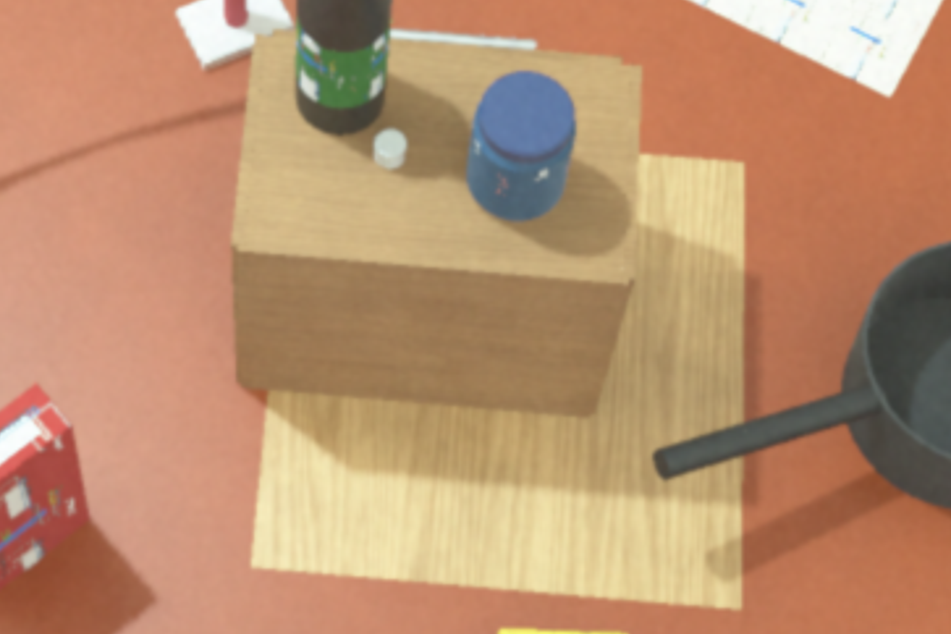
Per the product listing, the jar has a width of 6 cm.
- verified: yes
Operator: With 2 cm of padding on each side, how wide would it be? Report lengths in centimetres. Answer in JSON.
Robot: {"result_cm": 10}
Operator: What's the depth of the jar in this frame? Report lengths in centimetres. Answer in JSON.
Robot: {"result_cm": 164}
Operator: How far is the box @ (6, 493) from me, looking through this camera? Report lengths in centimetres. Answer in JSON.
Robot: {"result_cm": 172}
